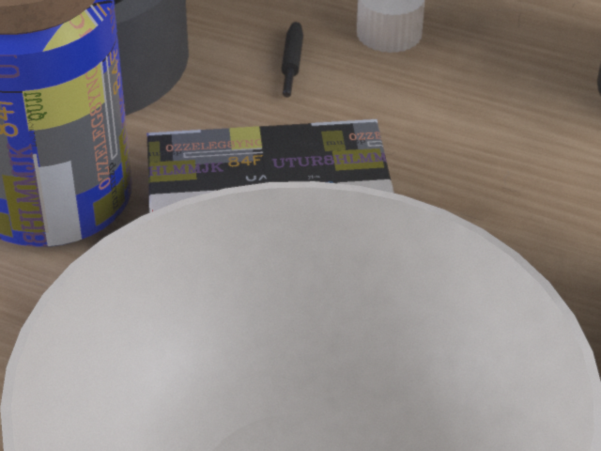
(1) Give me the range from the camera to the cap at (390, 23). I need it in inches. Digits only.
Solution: 24.1
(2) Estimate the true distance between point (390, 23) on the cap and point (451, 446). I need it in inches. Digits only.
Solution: 9.1
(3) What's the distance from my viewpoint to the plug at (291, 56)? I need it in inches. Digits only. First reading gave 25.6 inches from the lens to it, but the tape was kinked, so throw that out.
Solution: 23.8
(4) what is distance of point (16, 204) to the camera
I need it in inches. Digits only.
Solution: 19.9
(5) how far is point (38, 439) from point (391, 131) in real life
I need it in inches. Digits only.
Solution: 9.2
